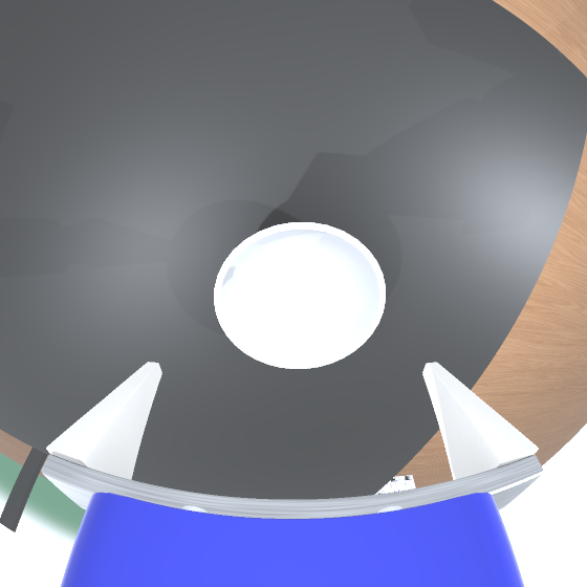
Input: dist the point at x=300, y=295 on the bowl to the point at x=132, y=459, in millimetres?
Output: About 115 mm.
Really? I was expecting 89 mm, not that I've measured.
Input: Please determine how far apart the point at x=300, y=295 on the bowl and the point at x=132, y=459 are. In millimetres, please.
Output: Close to 115 mm.
